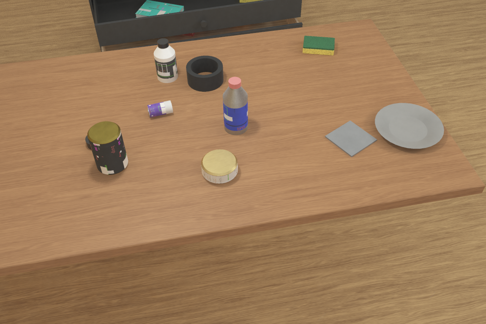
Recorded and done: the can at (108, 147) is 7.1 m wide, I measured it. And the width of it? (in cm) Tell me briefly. I think there's been a mix-up: it looks like 7.1 cm, not 7.1 m.
